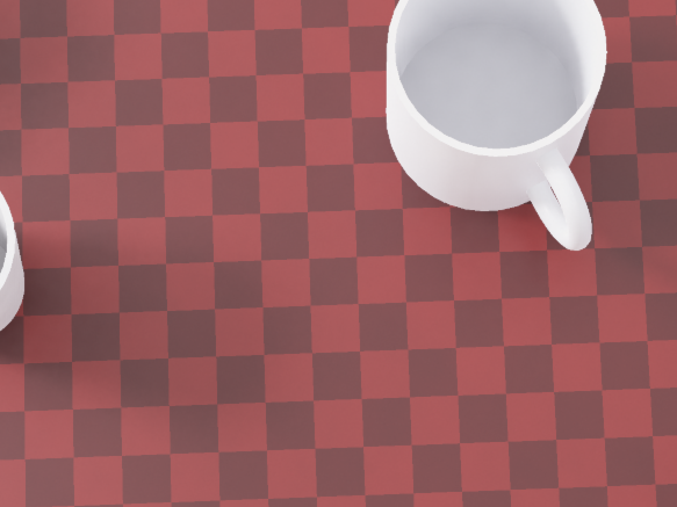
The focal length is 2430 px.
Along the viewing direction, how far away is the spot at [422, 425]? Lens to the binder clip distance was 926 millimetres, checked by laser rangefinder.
1054 millimetres.
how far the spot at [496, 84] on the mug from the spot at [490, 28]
26 millimetres.
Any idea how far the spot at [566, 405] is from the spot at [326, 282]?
118 millimetres.
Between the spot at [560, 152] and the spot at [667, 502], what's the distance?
165 millimetres.
